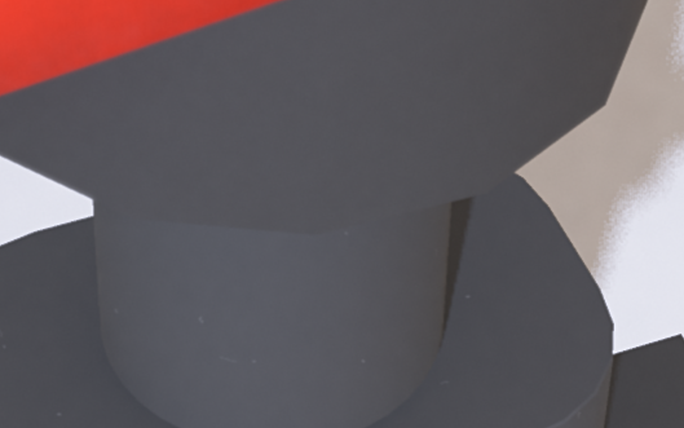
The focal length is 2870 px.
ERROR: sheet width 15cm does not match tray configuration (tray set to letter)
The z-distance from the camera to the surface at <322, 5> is 26cm.
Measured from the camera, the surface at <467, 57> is 28cm away.
